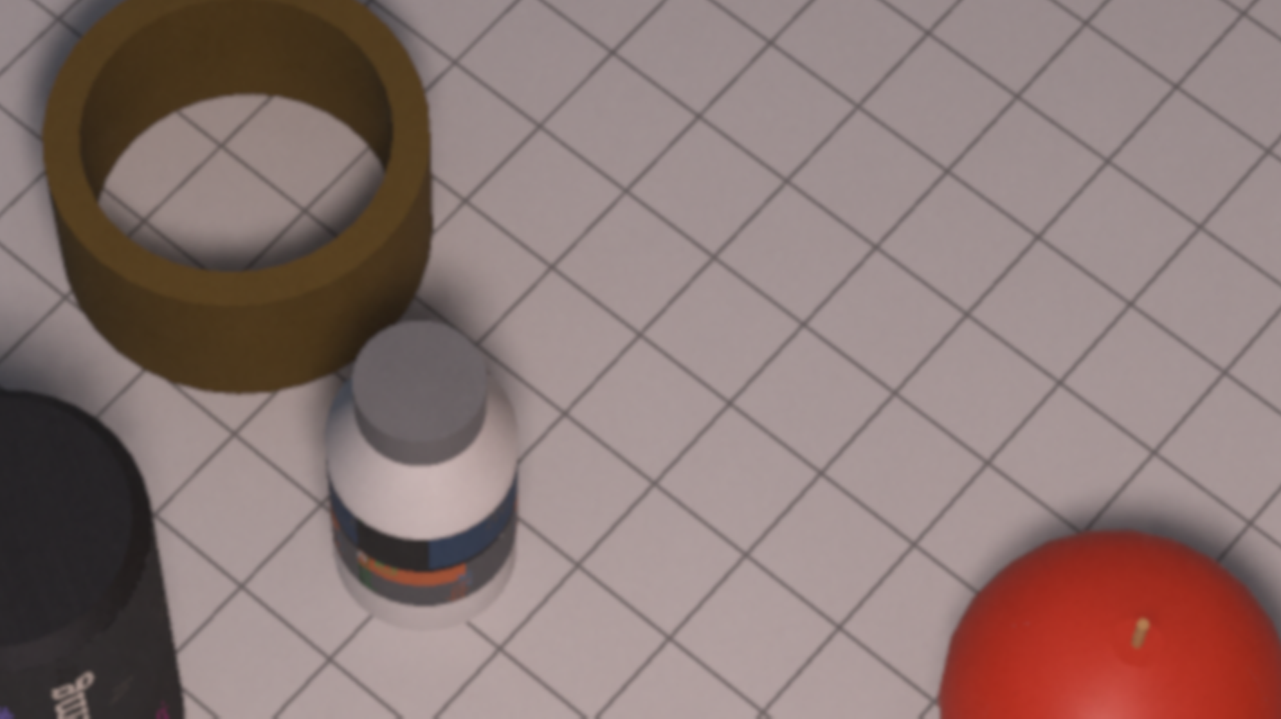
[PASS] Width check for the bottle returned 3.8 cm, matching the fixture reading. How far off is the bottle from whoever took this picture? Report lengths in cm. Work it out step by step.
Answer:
True size ~ 3.8 cm, as given
Endpoints: (329, 476), (518, 476)
Size in the image = 518 - 329 = 189 px
Focal length ~ 4330 px
Depth = focal length * true size / size in the image = 4330 * 3.8 / 189 = 87.1 cm
